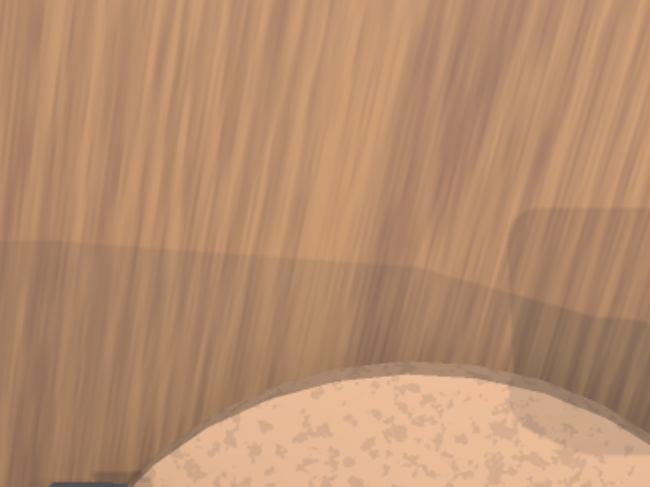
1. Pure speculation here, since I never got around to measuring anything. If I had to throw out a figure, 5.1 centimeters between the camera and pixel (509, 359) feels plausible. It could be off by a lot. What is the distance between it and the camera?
11.1 centimeters.
